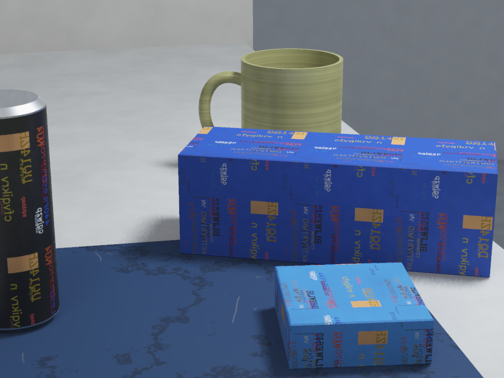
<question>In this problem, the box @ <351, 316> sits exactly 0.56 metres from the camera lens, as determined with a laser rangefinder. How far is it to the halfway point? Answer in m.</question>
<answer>0.28</answer>
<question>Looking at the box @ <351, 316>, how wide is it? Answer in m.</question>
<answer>0.088</answer>
